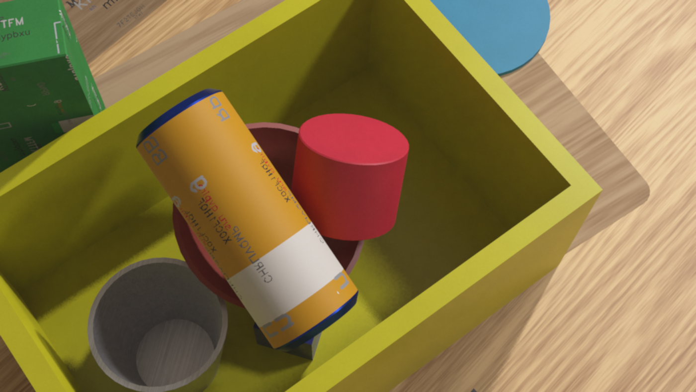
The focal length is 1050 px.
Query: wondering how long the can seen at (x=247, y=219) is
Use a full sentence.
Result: The span of the can seen at (x=247, y=219) along its longest direction is 133 millimetres.
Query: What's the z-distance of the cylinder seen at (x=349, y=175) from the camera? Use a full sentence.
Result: The cylinder seen at (x=349, y=175) has a depth from the camera of 536 millimetres.
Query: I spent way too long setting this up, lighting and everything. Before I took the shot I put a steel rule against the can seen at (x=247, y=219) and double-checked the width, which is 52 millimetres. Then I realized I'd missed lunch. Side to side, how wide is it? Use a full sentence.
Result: Edge to edge, the can seen at (x=247, y=219) spans 52 millimetres.
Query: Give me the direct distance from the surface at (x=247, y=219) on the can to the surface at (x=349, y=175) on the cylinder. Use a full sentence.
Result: The surface at (x=247, y=219) on the can and the surface at (x=349, y=175) on the cylinder are 58 millimetres apart.
